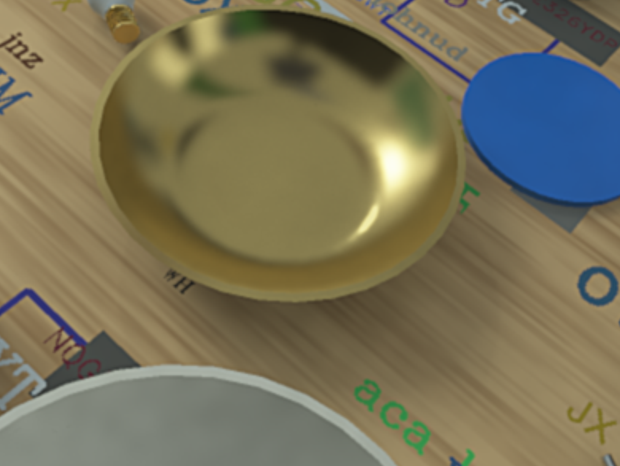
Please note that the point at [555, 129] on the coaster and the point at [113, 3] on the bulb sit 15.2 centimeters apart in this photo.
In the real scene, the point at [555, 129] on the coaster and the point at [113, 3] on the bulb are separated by 15.2 centimeters, point to point.
